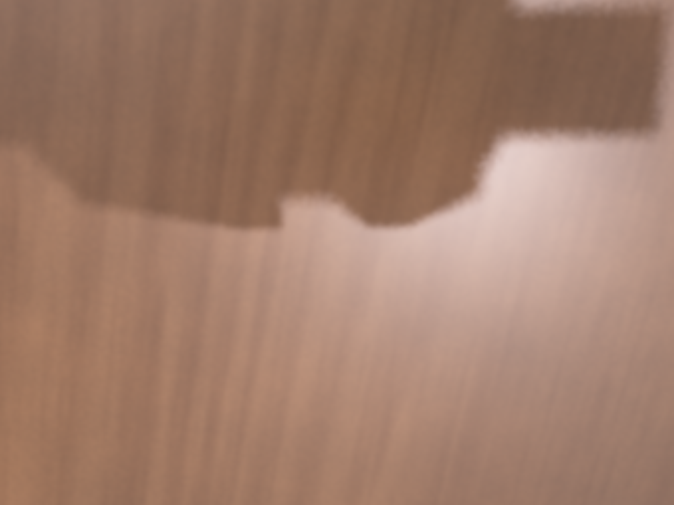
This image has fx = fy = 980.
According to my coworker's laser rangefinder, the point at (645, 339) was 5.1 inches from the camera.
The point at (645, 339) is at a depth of 5.1 inches.
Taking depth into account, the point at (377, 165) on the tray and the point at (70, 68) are 1.5 inches apart.
